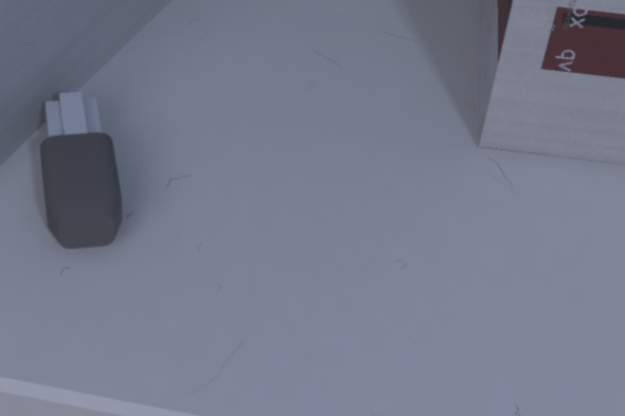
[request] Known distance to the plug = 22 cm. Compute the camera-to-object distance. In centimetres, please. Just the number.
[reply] 22
